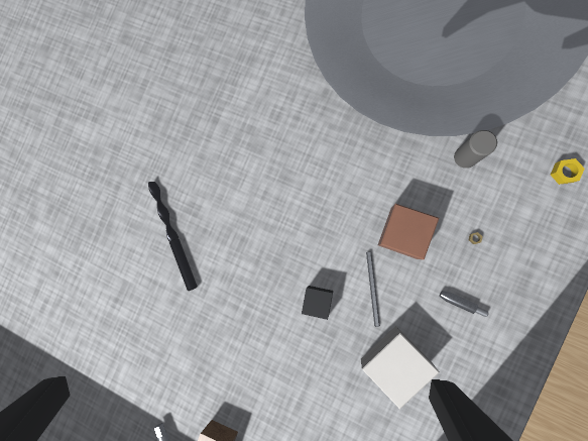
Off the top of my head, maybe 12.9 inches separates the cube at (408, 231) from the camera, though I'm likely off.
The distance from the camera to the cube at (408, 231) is 12.5 inches.
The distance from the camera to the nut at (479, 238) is 13.4 inches.
